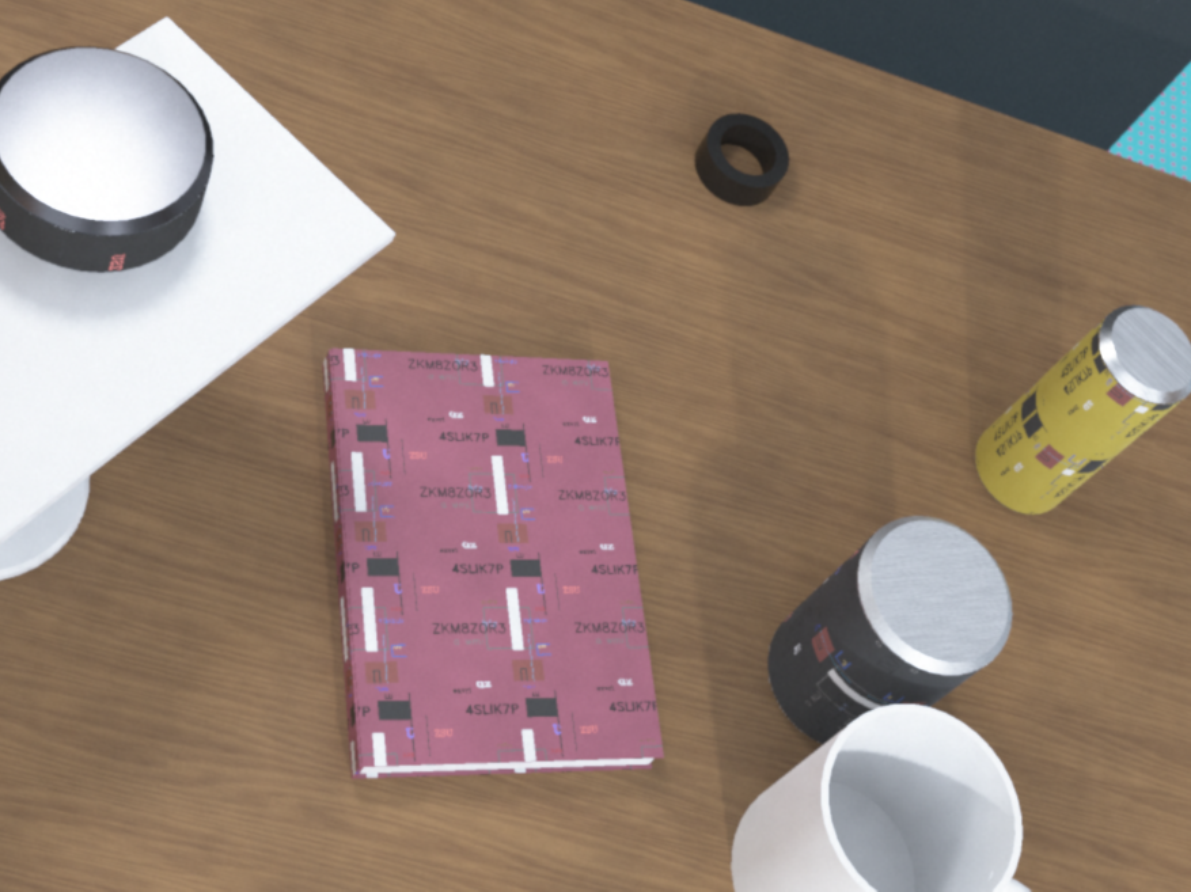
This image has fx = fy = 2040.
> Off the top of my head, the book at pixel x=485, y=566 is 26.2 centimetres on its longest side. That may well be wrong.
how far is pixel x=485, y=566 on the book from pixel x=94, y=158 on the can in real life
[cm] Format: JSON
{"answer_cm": 26.5}
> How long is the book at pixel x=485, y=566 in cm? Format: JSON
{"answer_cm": 19.9}
